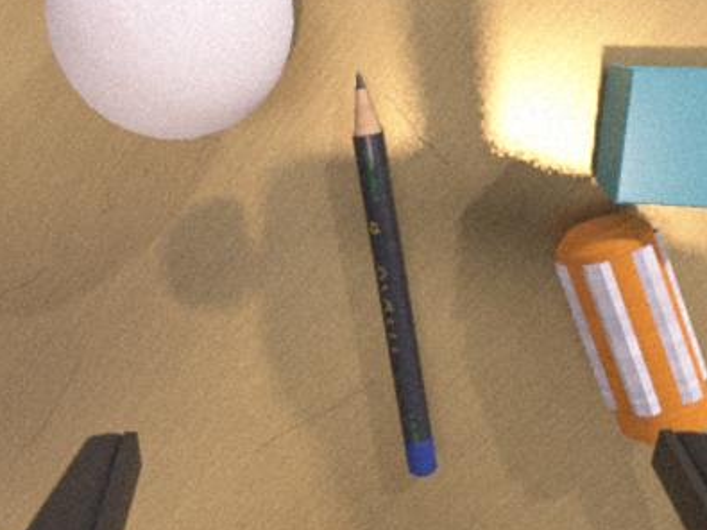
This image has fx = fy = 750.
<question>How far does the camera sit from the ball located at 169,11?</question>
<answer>12.7 cm</answer>
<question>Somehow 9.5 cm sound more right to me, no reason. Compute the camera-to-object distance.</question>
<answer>12.7 cm</answer>
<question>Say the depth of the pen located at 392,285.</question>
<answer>17.7 cm</answer>
